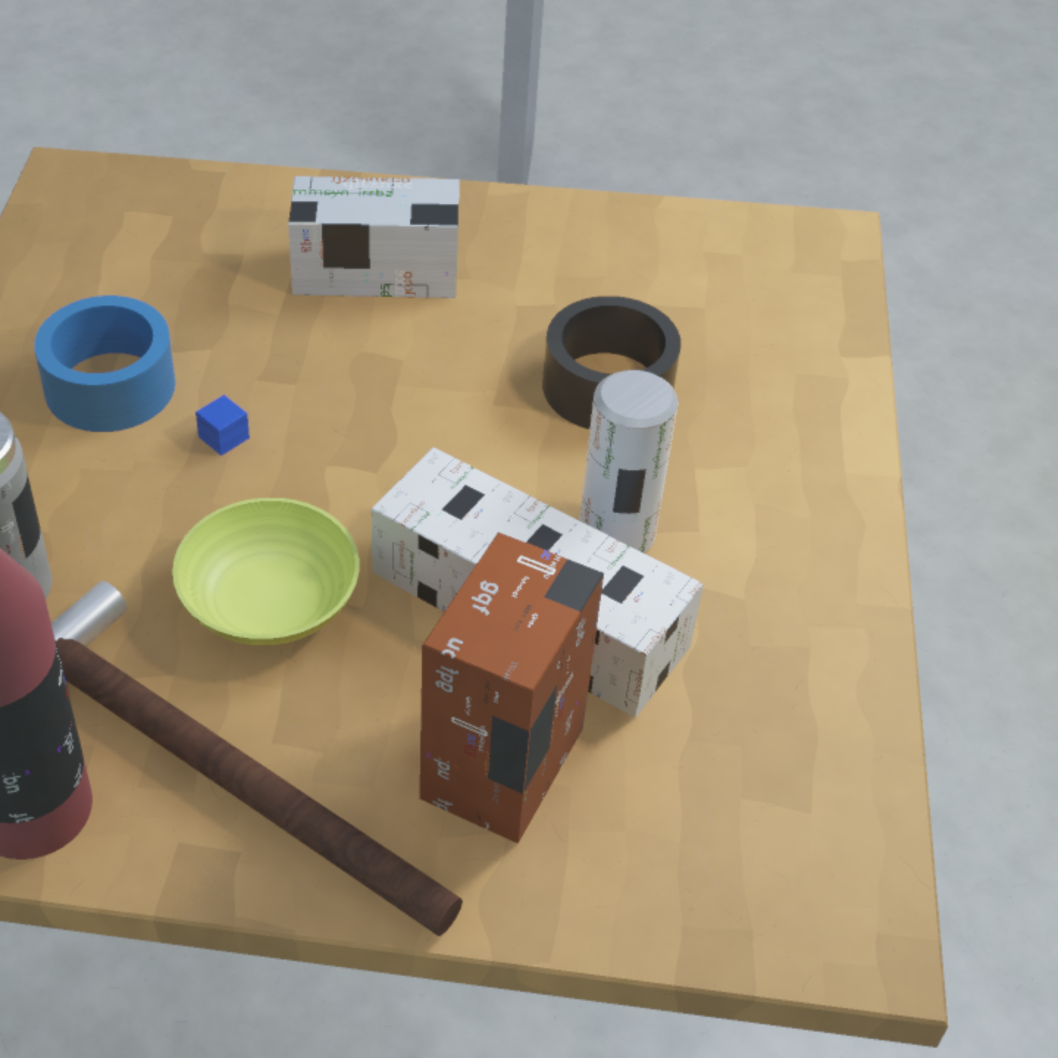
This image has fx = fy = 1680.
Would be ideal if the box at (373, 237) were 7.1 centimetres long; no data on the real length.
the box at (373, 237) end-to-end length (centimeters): 13
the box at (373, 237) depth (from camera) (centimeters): 130.1
